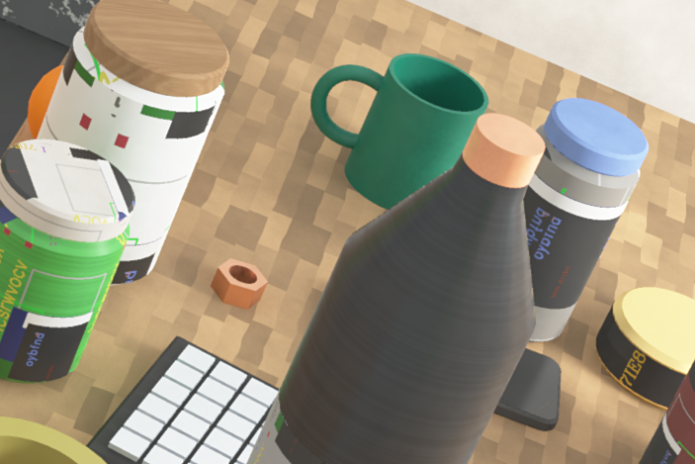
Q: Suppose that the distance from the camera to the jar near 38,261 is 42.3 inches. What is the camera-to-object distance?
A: That's given as 42.3 inches.
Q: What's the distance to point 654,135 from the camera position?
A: 59.7 inches from the camera.
